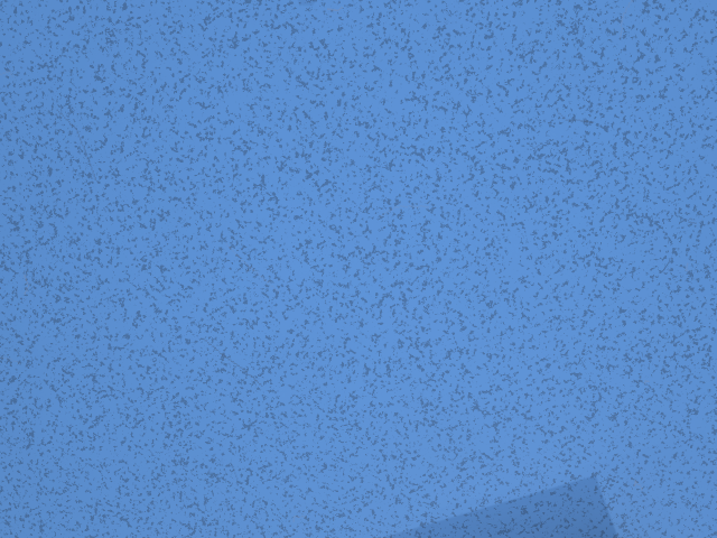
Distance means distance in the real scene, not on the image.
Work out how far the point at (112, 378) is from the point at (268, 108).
15.3 cm

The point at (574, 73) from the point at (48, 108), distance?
24 cm

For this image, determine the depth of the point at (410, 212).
25 cm

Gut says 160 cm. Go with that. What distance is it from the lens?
25 cm

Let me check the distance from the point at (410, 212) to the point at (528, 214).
5.4 cm

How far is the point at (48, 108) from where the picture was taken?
25.2 cm

